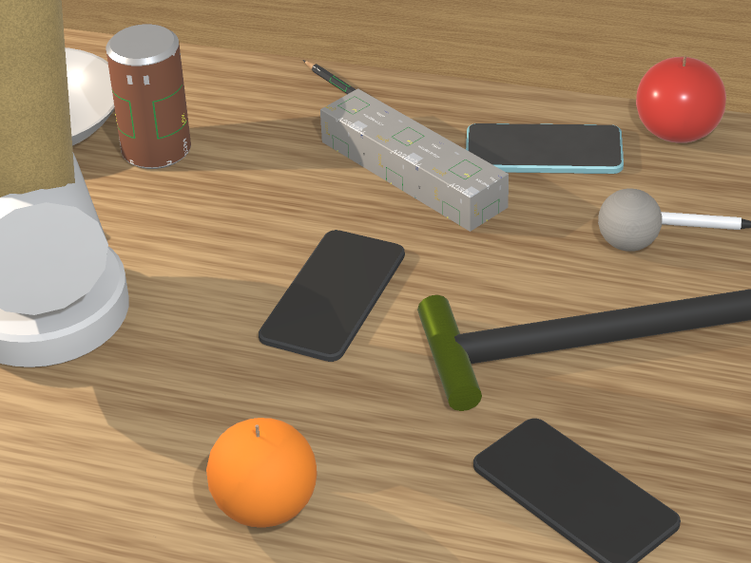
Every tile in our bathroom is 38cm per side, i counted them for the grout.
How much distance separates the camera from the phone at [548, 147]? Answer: ~163cm
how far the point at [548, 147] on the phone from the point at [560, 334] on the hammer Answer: ~27cm
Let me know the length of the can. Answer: ~13cm
